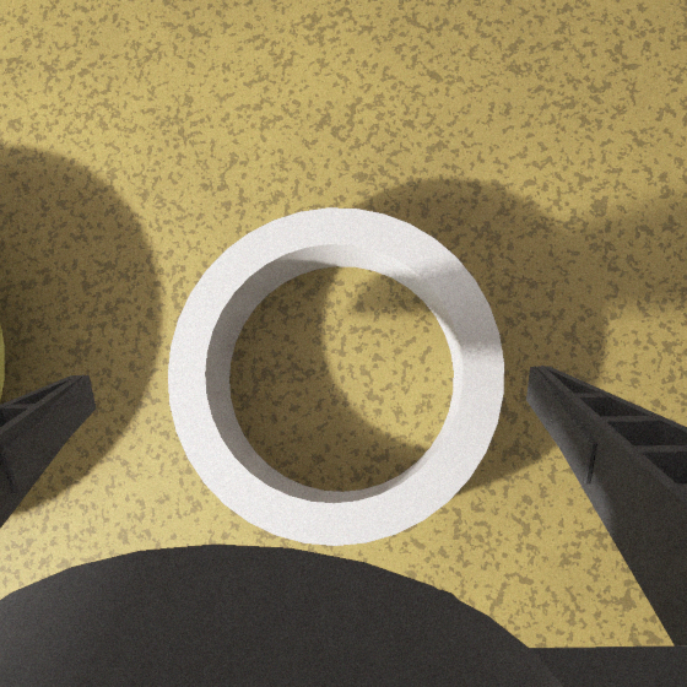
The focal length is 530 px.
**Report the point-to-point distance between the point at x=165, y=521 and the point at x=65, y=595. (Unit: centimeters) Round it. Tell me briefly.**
The distance is about 15 centimetres.

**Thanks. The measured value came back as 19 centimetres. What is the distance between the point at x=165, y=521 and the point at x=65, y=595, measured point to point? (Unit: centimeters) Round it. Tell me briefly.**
Using the given value, 19 centimetres.

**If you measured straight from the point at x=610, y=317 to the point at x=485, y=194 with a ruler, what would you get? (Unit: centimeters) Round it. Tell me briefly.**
I get 7 centimetres.

